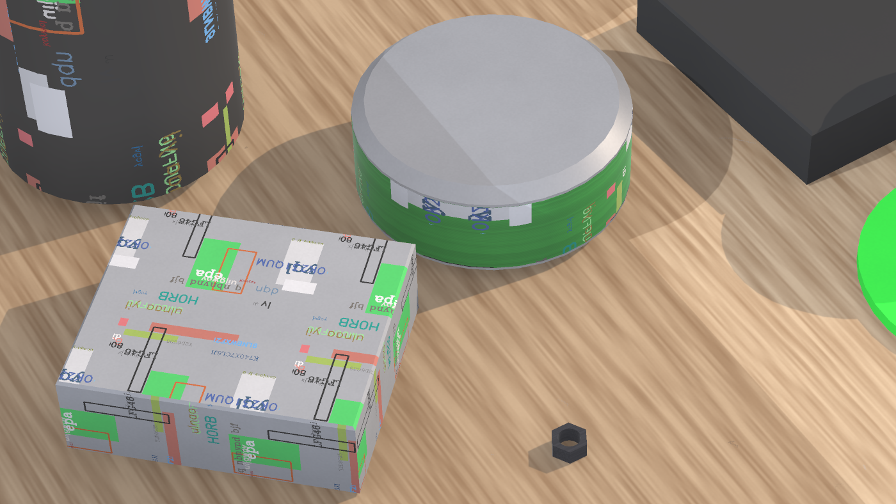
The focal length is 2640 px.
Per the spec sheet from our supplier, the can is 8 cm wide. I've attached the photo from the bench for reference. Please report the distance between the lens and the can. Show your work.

True size = 8.0 cm (given)
Endpoints: (354, 151), (631, 132)
Size in the image = sqrt((631 - 354)^2 + (151 - 132)^2) = 278 px
Depth = focal length * true size / size in the image = 2640 * 8.0 / 278 = 76.0 cm
